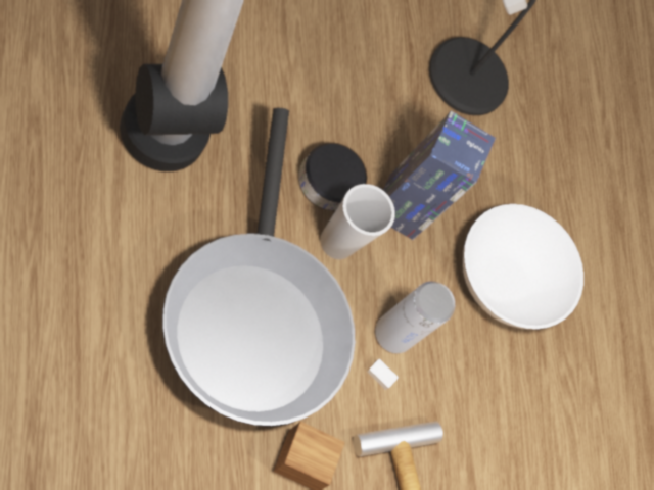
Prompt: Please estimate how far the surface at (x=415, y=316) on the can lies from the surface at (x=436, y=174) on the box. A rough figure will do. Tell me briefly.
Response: My estimate is 0.2 m.

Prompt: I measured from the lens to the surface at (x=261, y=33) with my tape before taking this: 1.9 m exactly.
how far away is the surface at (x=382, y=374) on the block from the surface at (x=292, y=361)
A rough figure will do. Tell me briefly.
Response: I get 0.1 m.

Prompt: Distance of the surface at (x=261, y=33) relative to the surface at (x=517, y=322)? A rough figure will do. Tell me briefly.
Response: It comes to 0.5 m.

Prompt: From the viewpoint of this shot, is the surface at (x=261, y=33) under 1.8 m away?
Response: No.

